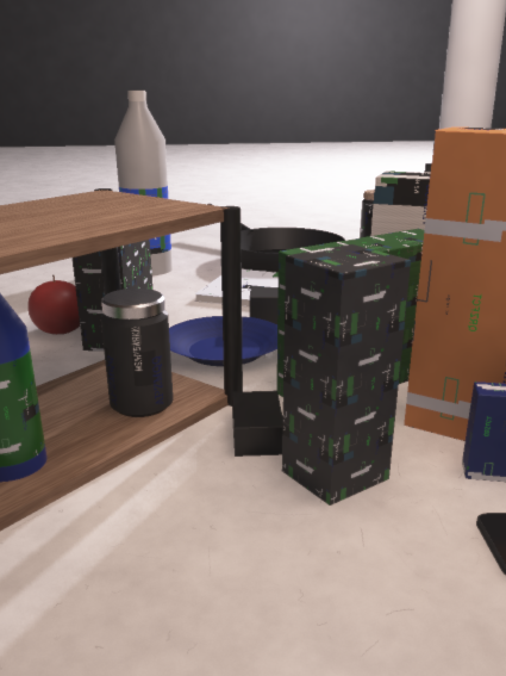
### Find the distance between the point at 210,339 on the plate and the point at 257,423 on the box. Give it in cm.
Around 31 centimetres

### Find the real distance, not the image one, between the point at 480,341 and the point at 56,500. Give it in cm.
Around 41 centimetres

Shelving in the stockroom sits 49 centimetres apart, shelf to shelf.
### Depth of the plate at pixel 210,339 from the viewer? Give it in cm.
Around 92 centimetres

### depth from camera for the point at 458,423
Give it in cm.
Around 65 centimetres

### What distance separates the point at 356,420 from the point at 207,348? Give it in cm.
Around 38 centimetres

